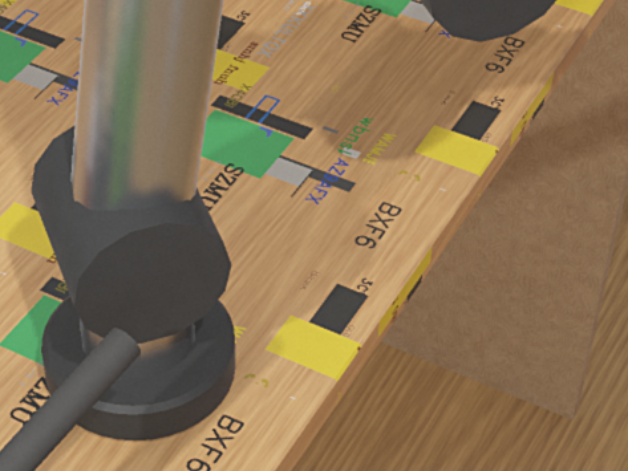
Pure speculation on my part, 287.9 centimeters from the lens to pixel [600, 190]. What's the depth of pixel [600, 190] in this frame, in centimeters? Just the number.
180

